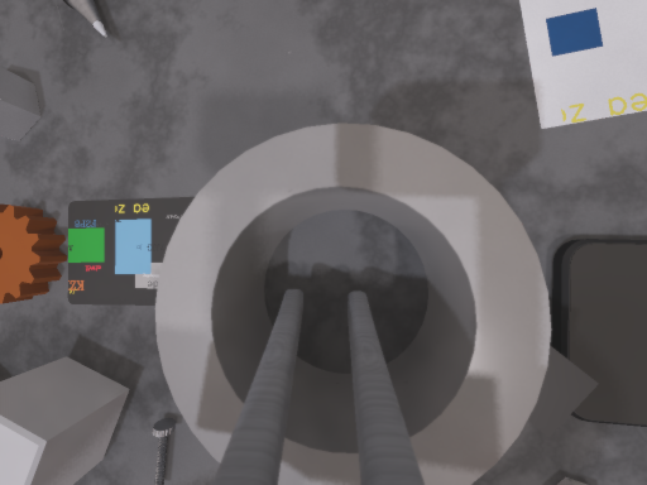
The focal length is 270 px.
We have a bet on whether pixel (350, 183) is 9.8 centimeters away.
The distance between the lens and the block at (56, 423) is 10.6 centimeters.
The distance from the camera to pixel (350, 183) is 7.7 centimeters.
